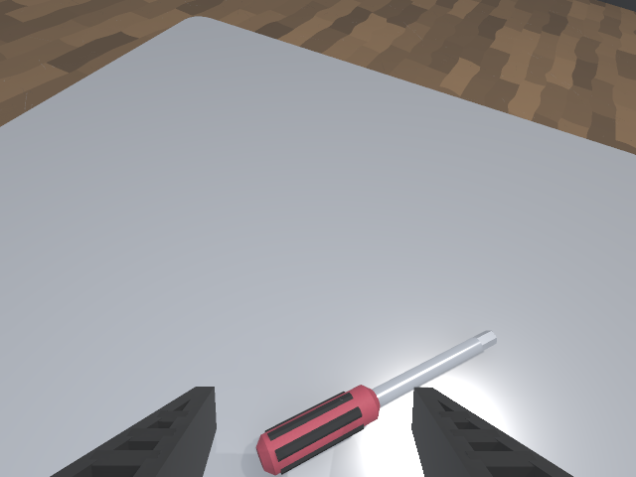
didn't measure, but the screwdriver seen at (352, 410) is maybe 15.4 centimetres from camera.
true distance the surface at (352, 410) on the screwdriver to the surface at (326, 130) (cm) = 19.8
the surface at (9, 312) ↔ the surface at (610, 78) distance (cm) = 54.2
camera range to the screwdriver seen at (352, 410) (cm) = 14.8
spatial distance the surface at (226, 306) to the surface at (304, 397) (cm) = 5.6
